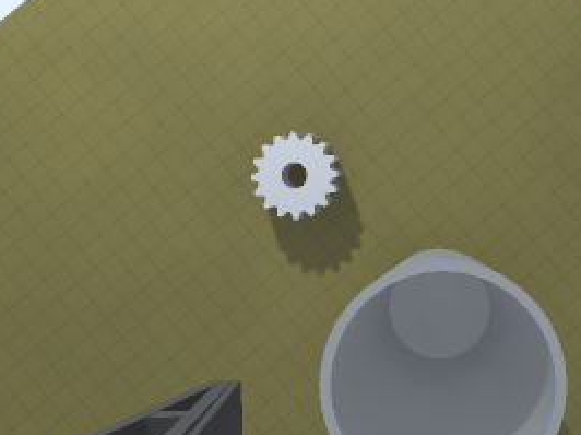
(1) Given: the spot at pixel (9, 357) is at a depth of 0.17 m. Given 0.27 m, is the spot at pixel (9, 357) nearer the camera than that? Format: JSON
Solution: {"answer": true}
